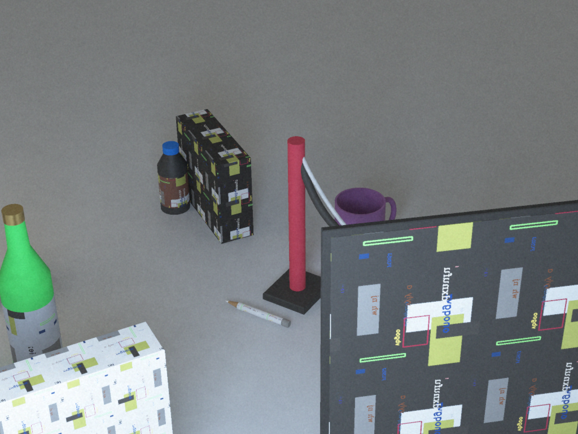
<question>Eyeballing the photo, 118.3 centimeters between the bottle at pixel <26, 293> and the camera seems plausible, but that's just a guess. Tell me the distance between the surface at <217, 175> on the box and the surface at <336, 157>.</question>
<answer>39.5 centimeters</answer>
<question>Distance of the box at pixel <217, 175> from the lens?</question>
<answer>192.8 centimeters</answer>
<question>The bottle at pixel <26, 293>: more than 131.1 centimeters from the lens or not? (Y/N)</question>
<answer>Y</answer>
